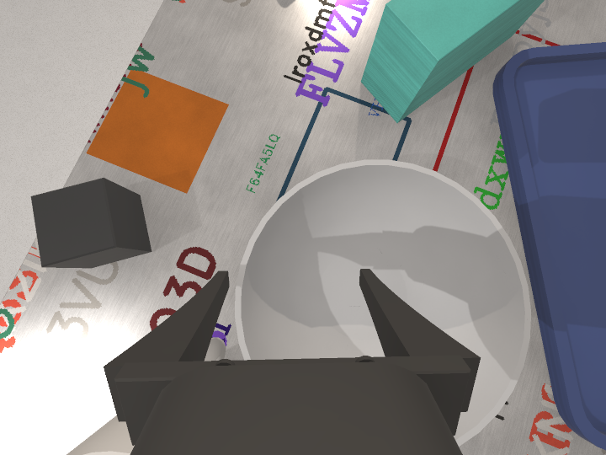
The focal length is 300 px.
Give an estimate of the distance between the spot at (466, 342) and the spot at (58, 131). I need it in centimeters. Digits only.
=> 145.2
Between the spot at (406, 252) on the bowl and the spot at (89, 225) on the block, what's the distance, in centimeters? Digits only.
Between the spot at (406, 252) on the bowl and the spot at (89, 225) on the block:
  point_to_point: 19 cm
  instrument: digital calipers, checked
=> 19
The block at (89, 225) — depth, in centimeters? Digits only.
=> 16.4
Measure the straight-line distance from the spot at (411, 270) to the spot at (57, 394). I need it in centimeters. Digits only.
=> 24
